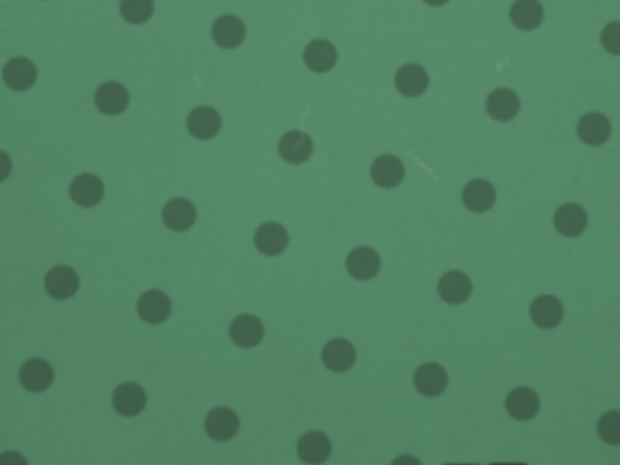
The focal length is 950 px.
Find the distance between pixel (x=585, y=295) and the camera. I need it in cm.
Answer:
It's roughly 20.8 centimetres from the lens.
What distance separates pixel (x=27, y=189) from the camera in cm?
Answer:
21.7 centimetres.
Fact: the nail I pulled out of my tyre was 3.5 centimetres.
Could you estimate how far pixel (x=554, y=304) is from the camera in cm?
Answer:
Its depth is about 20.8 centimetres.
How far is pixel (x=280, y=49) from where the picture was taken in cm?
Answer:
About 21.3 centimetres.
